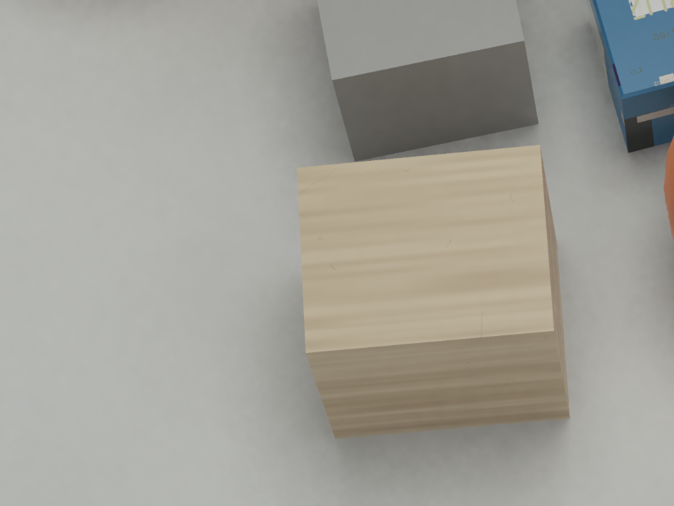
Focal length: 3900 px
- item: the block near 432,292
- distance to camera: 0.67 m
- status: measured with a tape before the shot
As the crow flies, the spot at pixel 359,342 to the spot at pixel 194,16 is 0.1 m.
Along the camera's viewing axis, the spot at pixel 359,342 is 0.67 m out.
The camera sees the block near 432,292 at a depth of 0.67 m.
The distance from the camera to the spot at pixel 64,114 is 0.74 m.
